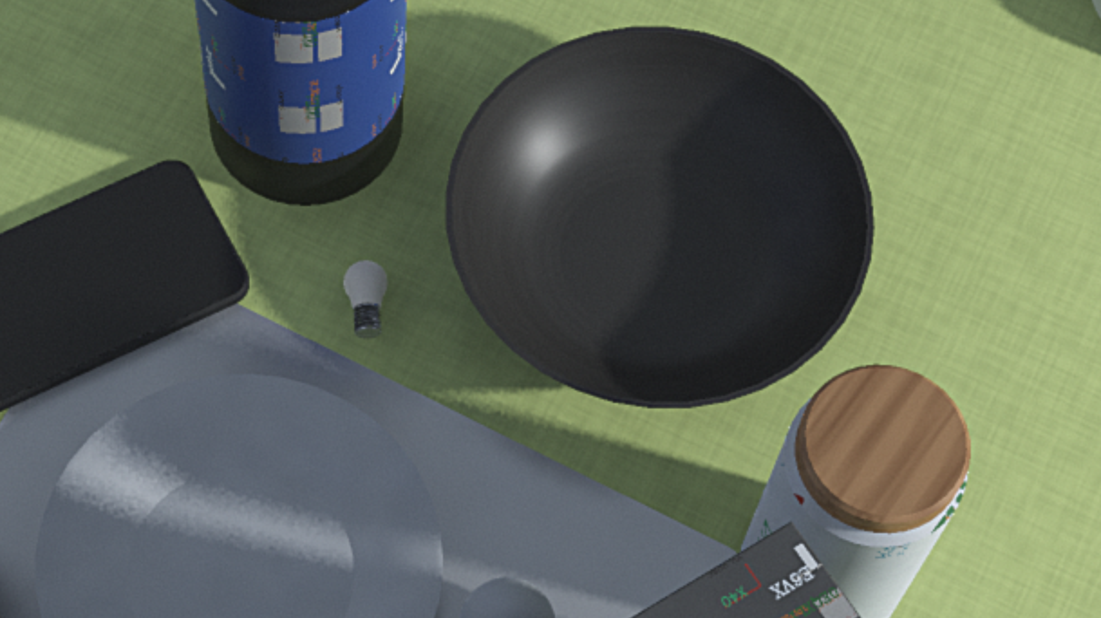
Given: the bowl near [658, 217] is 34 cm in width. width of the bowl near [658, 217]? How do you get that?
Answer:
Real size: about 34.0 cm (as stated)
No estimate is needed, so the answer is 34.0 cm.
